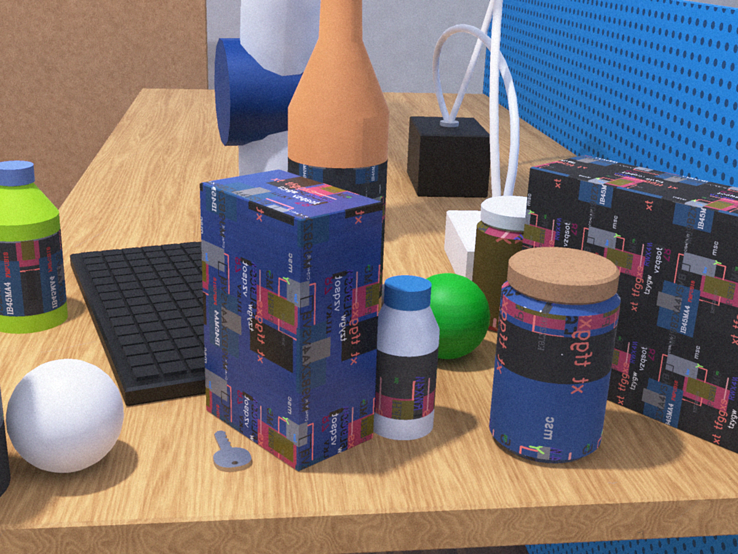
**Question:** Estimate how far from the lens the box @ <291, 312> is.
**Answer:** 527 millimetres

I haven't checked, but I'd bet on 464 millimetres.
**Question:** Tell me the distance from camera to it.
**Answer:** 527 millimetres

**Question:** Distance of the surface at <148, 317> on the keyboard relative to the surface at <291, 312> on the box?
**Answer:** 242 millimetres

